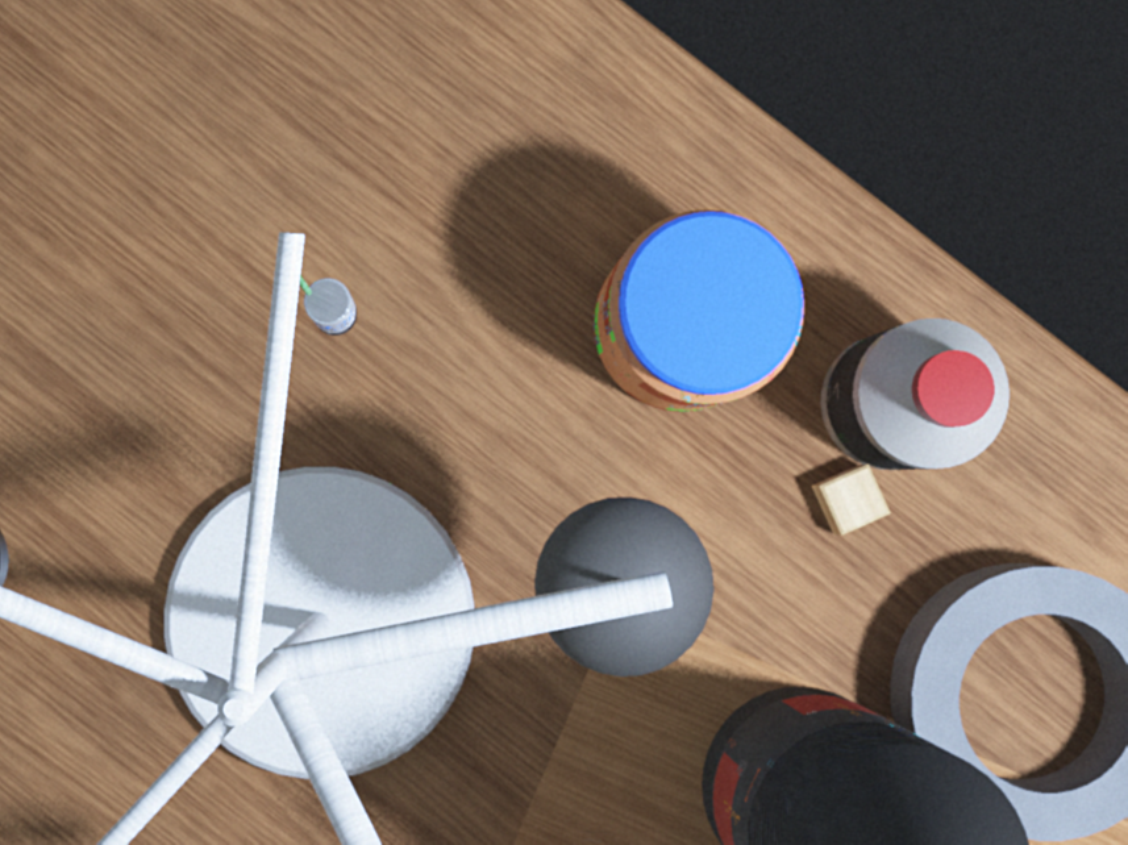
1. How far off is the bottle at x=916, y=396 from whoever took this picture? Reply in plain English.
The depth is 0.89 meters.
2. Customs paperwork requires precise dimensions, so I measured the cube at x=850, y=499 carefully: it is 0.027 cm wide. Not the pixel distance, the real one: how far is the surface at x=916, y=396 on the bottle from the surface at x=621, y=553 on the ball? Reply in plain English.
0.152 meters
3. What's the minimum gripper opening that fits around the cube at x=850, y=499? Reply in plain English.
0.027 cm can't be right. It looks like about 0.027 meters.
